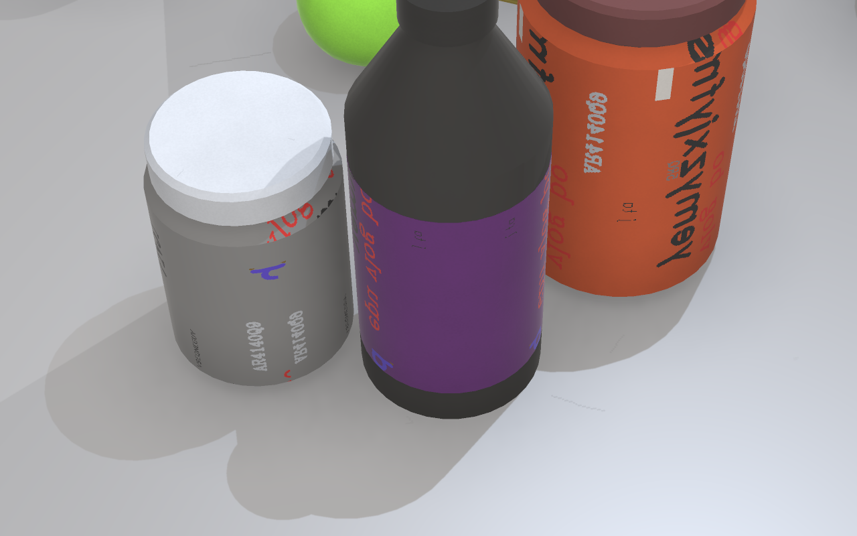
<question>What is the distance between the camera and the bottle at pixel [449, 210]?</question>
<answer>The distance between the lens and the bottle at pixel [449, 210] is 20 inches.</answer>
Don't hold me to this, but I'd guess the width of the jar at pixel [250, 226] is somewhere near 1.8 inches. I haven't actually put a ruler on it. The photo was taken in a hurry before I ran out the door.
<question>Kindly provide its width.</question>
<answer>The span of the jar at pixel [250, 226] from edge to edge is 2.5 inches.</answer>
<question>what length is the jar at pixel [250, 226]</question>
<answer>The span of the jar at pixel [250, 226] along its longest direction is 4.4 inches.</answer>
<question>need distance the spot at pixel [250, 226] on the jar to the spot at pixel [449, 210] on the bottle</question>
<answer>As the crow flies, the spot at pixel [250, 226] on the jar to the spot at pixel [449, 210] on the bottle is 2.7 inches.</answer>
